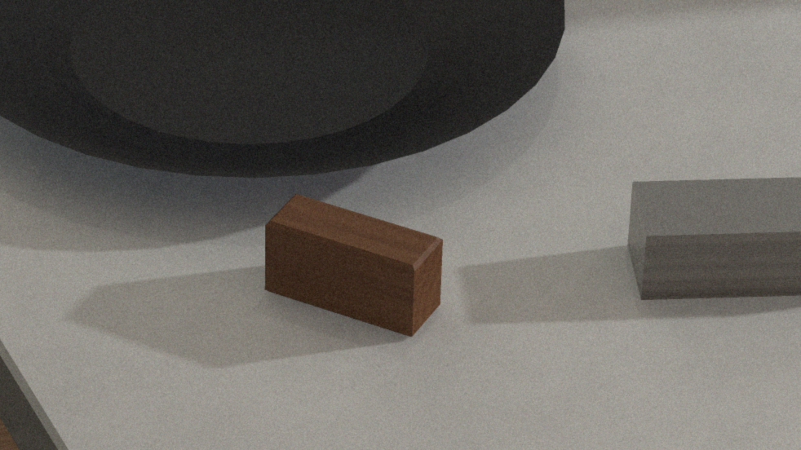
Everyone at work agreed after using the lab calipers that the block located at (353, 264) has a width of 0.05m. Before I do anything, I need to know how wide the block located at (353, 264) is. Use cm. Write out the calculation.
True span = 5.0 cm (given)
No estimate is needed, so the answer is 5.0 cm.
